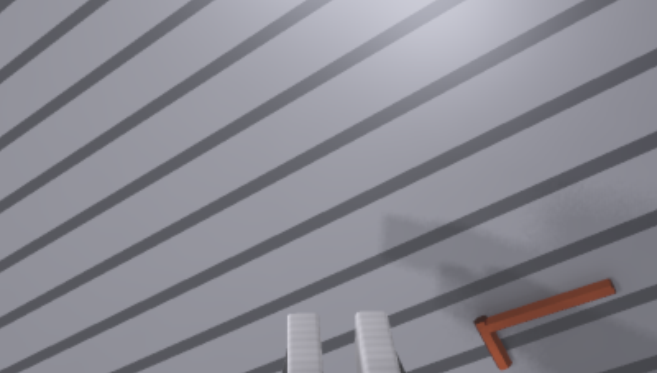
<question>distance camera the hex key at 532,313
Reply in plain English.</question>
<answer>I'd say 0.197 meters.</answer>
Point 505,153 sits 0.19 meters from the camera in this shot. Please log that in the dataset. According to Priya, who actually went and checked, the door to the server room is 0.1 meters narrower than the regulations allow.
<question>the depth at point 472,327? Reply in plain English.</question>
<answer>The depth is 0.212 meters.</answer>
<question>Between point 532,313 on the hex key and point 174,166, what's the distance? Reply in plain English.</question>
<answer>0.12 meters</answer>
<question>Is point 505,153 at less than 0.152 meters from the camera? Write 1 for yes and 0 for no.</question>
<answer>0</answer>
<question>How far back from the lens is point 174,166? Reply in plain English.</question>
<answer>Depth: 0.226 meters.</answer>
